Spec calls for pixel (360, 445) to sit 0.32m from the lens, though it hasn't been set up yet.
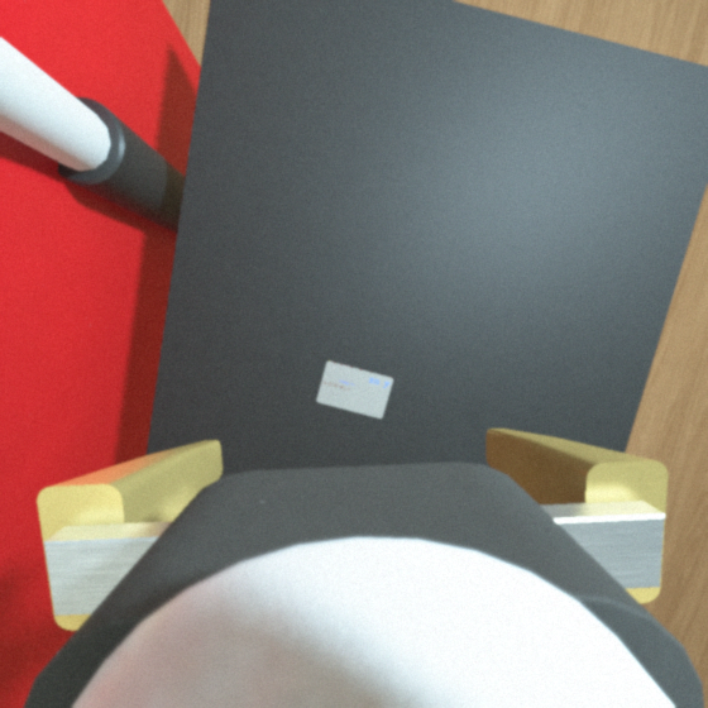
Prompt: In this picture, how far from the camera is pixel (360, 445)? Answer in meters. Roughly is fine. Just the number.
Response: 0.42

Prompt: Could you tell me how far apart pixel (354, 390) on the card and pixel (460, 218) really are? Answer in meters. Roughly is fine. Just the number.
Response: 0.24

